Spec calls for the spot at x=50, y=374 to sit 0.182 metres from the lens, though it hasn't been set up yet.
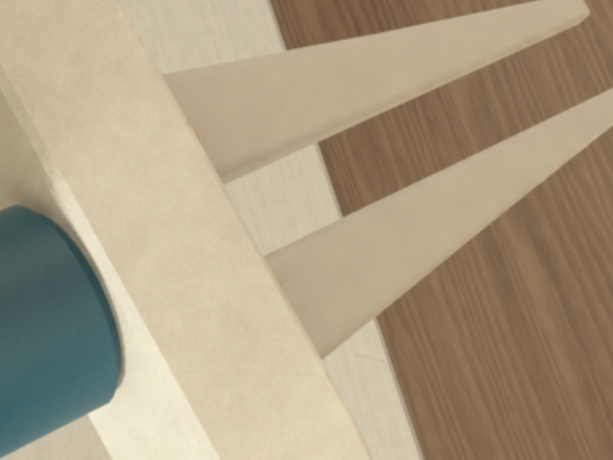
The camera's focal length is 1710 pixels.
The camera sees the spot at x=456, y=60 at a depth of 0.397 metres.
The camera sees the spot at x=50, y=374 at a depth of 0.323 metres.
